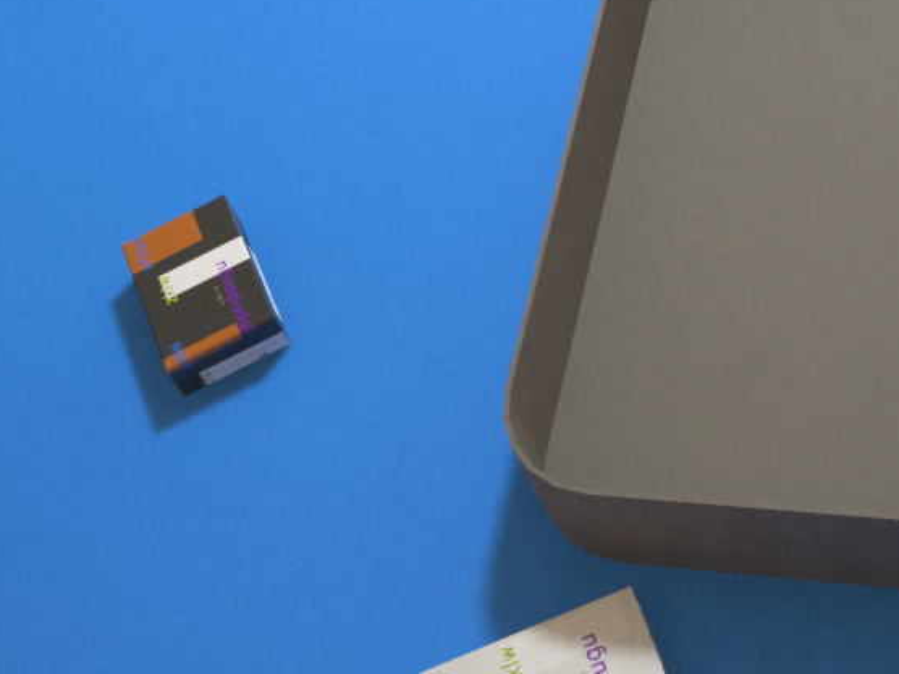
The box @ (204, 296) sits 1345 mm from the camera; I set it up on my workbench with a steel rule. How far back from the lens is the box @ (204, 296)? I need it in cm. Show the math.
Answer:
Depth = 134.5 cm (from the question)
No estimate is needed, so the answer is 134.5 cm.
